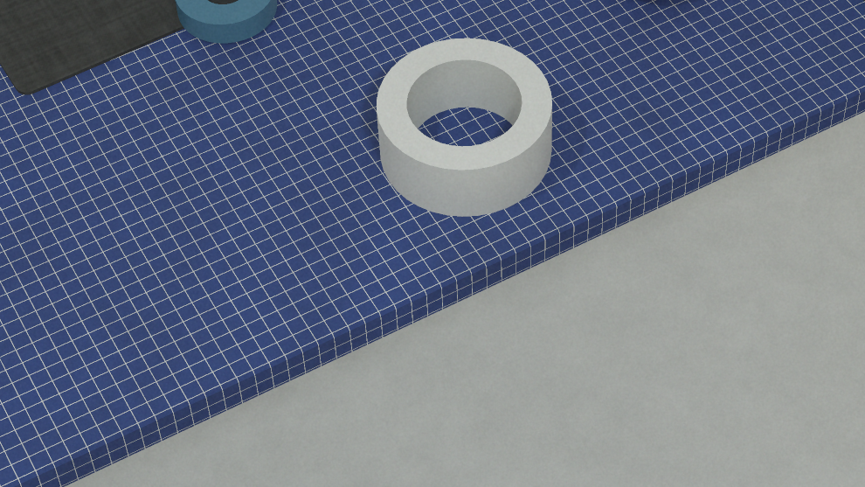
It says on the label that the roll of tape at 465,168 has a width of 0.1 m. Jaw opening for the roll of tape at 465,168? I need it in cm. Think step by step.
True span ~ 10.0 cm (your figure)
So the width is 10.0 cm.
